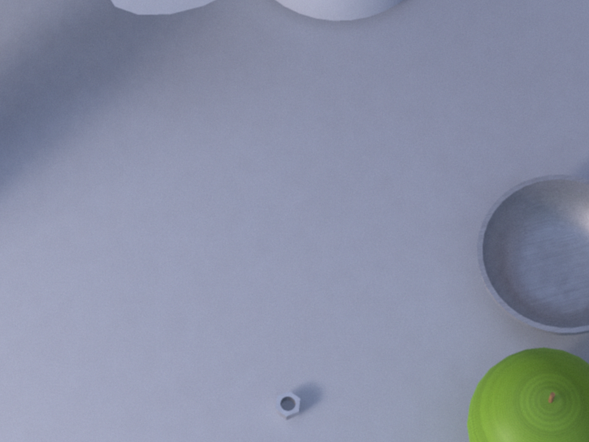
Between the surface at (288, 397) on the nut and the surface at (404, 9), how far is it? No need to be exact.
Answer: around 26 centimeters
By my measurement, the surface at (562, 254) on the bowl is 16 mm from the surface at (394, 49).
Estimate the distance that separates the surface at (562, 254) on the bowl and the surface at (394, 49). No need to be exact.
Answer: That 16 mm doesn't fit this picture. I'd estimate 16 centimeters.
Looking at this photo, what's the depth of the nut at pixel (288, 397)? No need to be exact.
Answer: around 125 centimeters
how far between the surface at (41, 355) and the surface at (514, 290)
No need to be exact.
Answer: around 27 centimeters
